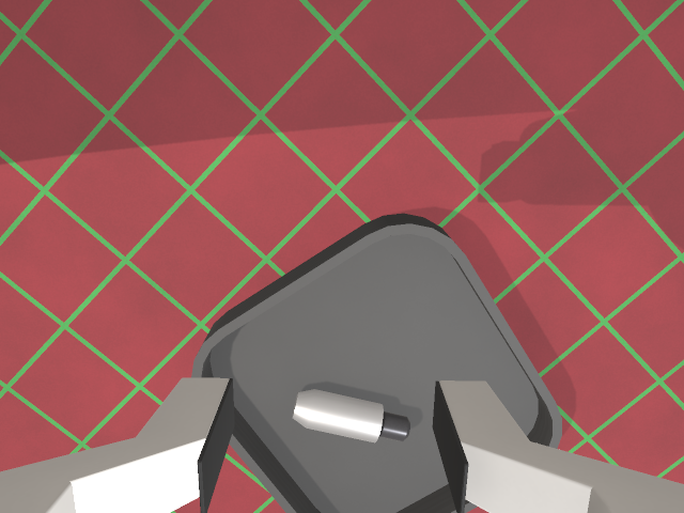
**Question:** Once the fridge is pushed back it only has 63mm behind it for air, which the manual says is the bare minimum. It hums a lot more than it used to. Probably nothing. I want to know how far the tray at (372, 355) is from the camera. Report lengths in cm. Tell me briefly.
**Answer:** It's 24.8 cm away.

